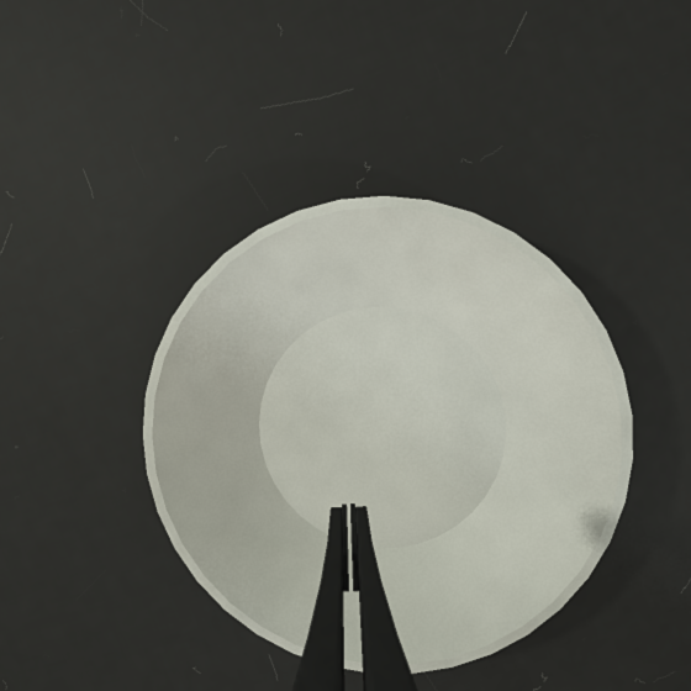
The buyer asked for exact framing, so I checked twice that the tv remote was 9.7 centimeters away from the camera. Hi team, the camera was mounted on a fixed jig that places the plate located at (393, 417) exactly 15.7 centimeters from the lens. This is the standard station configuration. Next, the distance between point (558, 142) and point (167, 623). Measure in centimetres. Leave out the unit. 17.9
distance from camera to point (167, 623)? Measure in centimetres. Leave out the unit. 17.5
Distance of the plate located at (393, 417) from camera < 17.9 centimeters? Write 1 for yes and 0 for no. 1
